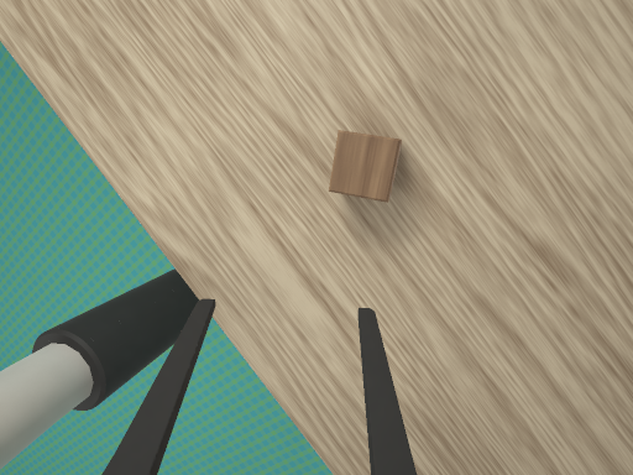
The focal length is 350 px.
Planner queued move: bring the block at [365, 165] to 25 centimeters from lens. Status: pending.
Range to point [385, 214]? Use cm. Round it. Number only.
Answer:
25
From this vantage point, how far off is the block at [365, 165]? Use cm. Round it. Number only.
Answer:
21
